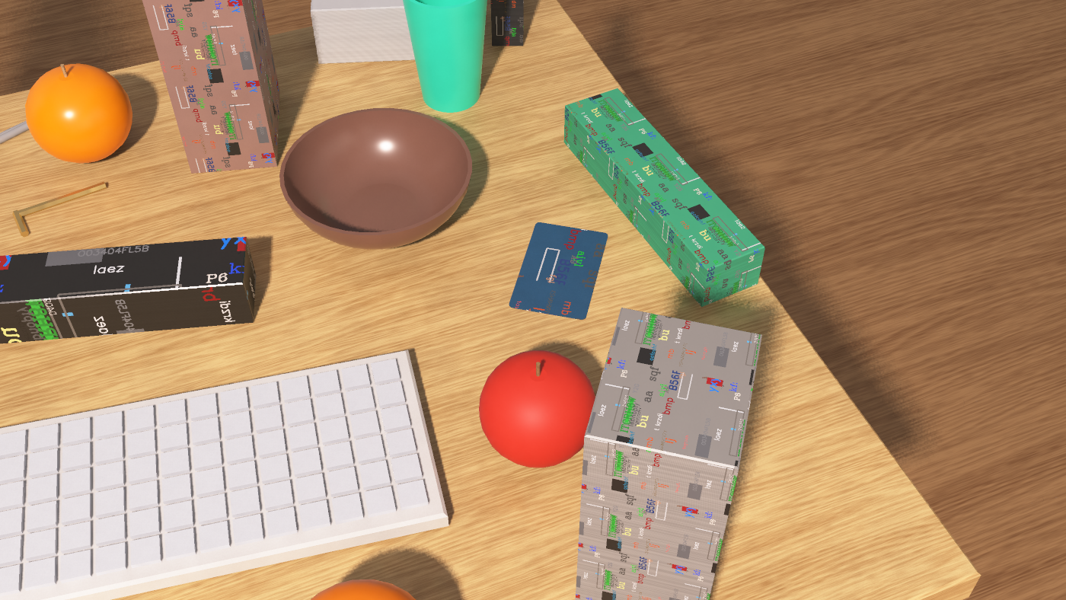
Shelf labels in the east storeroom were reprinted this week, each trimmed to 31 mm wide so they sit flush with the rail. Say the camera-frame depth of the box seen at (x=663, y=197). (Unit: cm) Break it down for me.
True size ~ 5.8 cm
Opposite edges: (629, 221), (691, 169)
Size in the image = sqrt((691 - 629)**2 + (221 - 169)**2) = 81 px
Focal length ~ 1180 px
Distance = focal length * true size / size in the image = 1180 * 5.8 / 81 = 84.5 cm
